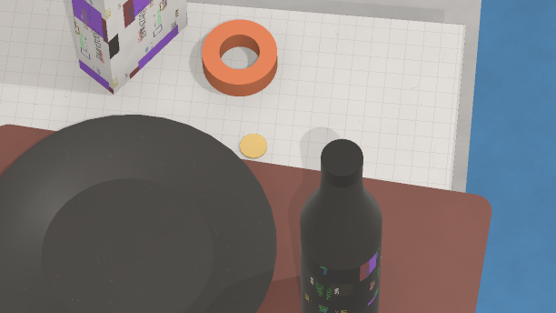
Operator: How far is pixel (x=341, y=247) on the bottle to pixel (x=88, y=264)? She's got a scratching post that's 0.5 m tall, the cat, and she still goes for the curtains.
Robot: 0.25 m
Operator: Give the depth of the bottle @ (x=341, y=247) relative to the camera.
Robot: 2.43 m
